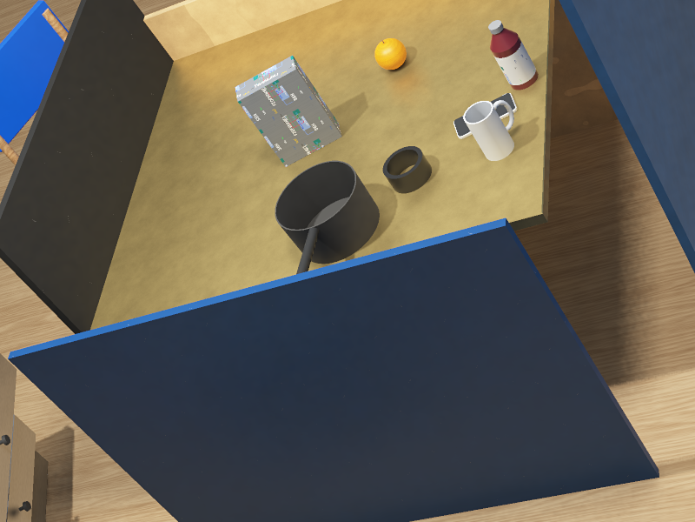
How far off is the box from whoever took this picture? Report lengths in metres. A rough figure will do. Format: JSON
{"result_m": 3.2}
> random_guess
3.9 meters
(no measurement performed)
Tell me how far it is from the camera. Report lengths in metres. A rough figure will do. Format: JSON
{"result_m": 3.2}
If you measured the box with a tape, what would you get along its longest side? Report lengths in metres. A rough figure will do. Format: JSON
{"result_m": 0.2}
